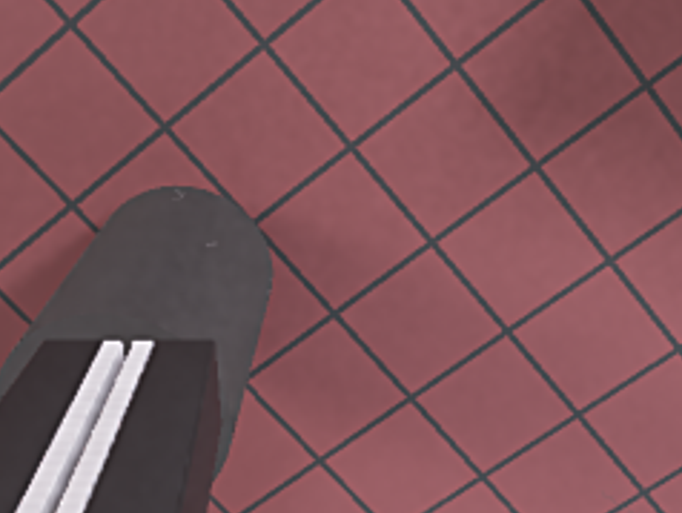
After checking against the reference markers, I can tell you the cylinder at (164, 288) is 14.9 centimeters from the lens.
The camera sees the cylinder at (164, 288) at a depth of 14.9 centimeters.
